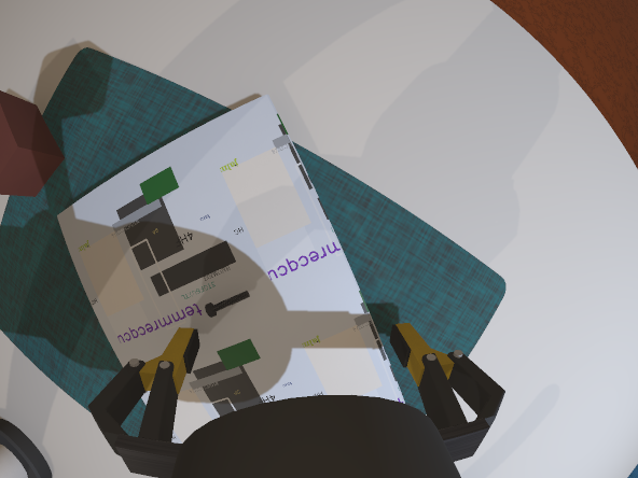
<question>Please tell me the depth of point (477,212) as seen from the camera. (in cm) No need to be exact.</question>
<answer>18 cm</answer>
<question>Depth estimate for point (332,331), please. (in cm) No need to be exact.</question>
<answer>16 cm</answer>
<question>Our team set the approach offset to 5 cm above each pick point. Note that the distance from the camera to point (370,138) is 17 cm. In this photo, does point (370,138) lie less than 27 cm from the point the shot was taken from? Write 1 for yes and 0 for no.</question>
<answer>1</answer>
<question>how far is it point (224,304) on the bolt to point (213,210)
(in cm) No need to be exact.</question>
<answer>5 cm</answer>
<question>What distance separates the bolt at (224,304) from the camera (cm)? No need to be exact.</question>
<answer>15 cm</answer>
